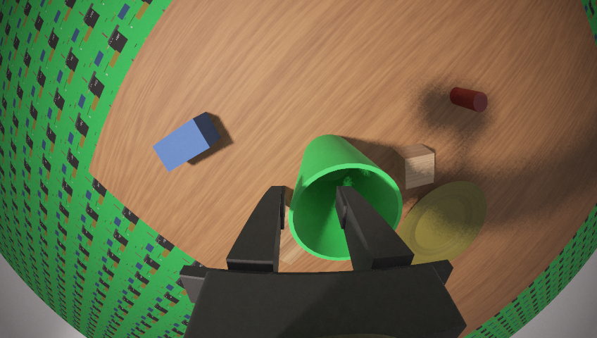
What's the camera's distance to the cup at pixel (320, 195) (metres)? 0.237
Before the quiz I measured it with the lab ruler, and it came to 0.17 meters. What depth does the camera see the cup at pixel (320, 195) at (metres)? 0.17
